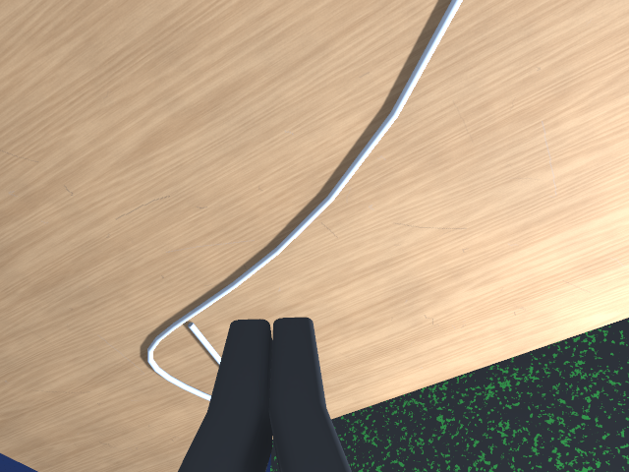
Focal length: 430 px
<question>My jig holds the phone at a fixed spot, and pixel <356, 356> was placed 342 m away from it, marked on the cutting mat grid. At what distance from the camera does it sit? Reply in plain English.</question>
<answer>That 342 m doesn't fit this picture. I'd estimate 342 millimeters.</answer>
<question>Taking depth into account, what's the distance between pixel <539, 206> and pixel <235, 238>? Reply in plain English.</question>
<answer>My estimate is 187 millimeters.</answer>
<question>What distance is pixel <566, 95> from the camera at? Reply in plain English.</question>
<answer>It's 224 millimeters away.</answer>
